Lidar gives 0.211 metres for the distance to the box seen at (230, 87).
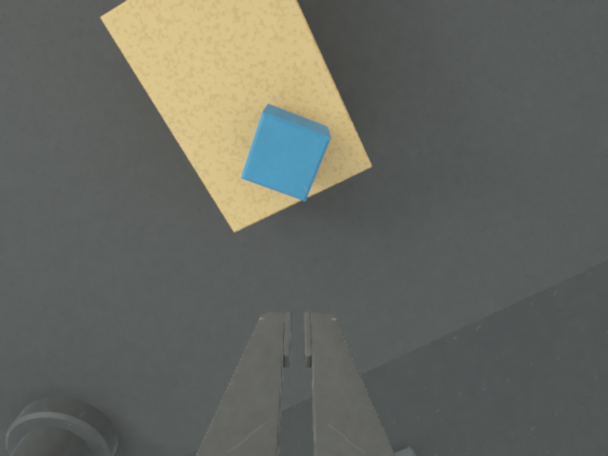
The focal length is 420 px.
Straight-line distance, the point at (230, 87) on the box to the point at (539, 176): 0.221 metres.
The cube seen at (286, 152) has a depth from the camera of 0.191 metres.
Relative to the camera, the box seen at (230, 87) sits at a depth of 0.211 metres.
